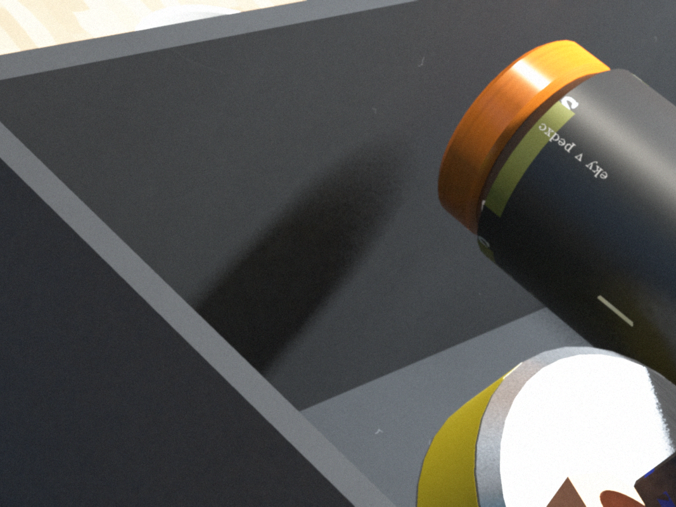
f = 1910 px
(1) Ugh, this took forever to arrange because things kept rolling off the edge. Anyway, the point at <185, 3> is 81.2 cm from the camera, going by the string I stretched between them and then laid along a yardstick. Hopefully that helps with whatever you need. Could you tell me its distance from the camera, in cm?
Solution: 81.2 cm from the camera.
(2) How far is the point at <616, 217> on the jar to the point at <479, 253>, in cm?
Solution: Straight line: 15.5 cm.
